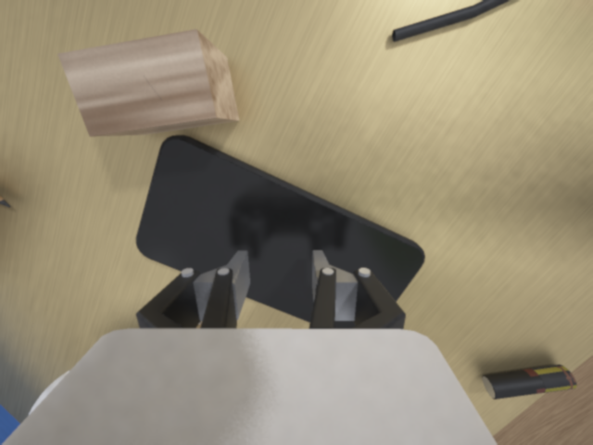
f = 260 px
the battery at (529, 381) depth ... 169 millimetres
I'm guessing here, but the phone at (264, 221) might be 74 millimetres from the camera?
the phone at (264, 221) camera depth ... 139 millimetres
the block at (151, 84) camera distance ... 93 millimetres
